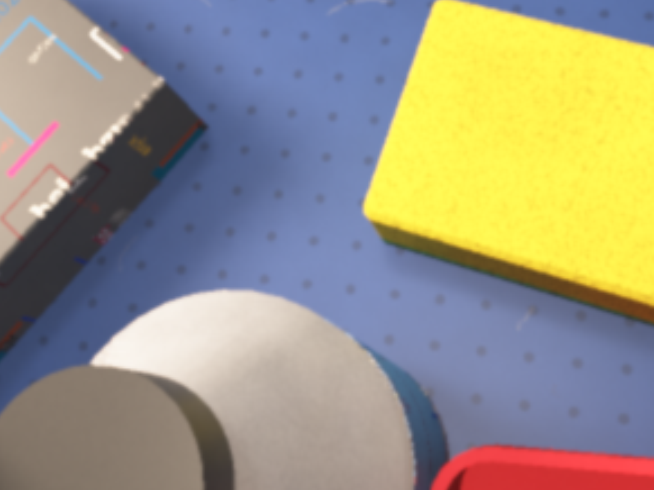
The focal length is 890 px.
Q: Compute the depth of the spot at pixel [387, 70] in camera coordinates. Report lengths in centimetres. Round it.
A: 30 centimetres
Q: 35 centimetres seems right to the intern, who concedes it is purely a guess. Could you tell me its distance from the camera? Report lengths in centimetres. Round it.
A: 30 centimetres
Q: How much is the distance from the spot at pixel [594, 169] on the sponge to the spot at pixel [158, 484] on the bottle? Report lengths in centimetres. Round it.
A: 17 centimetres
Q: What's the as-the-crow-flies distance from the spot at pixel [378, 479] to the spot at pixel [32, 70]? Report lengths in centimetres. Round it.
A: 19 centimetres
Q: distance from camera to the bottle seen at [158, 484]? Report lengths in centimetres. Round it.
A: 11 centimetres
